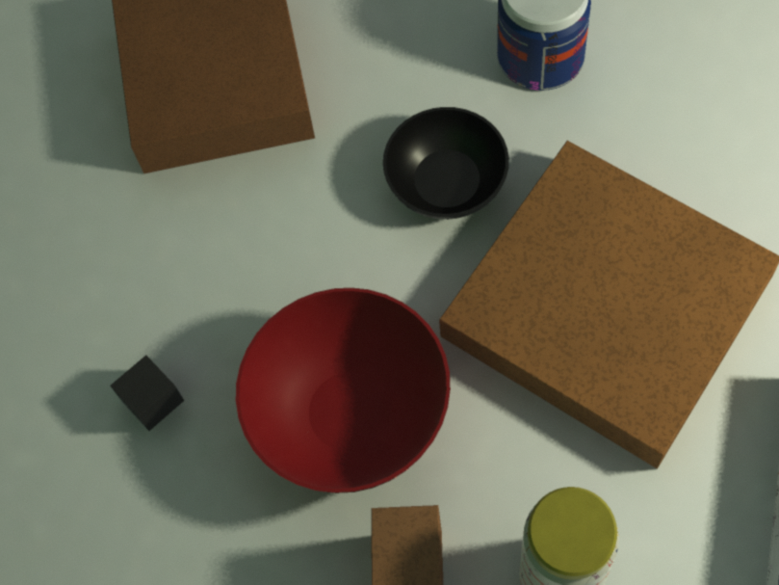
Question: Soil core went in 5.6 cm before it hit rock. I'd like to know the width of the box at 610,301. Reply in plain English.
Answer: Measured across, the box at 610,301 comes to 21.2 cm.

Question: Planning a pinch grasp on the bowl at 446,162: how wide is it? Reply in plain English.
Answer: The bowl at 446,162 measures 10.6 cm across.

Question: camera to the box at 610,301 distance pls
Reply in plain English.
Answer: The box at 610,301 has a depth from the camera of 108.2 cm.

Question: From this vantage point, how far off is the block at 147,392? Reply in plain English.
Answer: In camera coordinates, the block at 147,392 has a depth of 105.5 cm.

